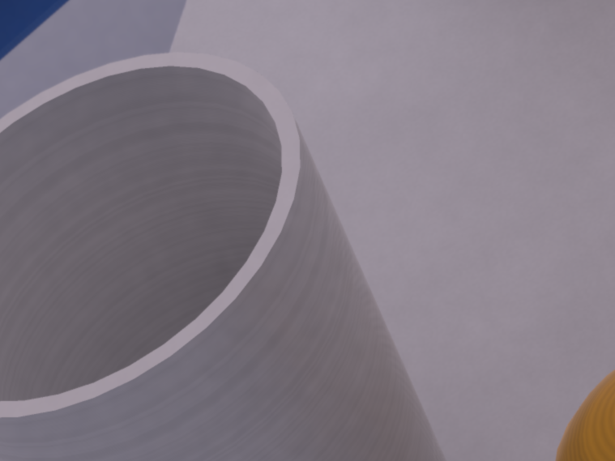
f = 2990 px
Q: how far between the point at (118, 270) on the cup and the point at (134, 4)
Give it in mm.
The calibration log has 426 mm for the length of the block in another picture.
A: 1763 mm
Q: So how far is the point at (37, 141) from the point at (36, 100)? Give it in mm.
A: 7 mm
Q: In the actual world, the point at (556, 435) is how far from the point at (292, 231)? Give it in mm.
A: 97 mm
